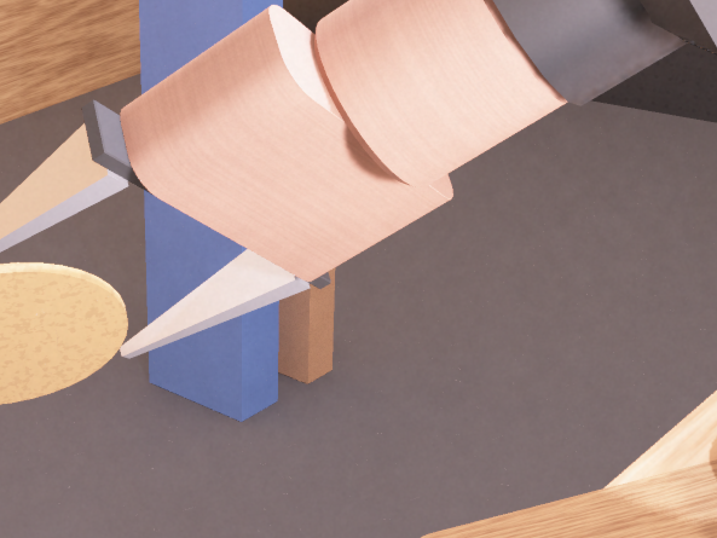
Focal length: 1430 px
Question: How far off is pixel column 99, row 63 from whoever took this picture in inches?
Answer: 165.9

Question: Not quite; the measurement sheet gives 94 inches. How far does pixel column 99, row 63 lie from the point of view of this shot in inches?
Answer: 94

